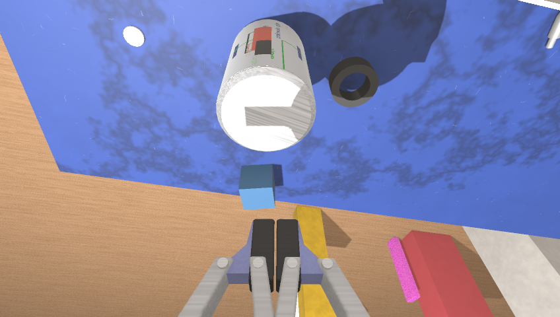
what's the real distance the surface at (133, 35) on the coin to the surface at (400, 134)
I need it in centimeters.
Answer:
Around 32.2 centimeters
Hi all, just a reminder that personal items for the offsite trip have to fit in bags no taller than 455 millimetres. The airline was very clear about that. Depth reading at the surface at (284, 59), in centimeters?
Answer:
Around 19.4 centimeters
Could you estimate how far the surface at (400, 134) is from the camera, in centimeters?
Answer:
Around 35.4 centimeters
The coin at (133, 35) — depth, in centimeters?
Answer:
Around 26.4 centimeters
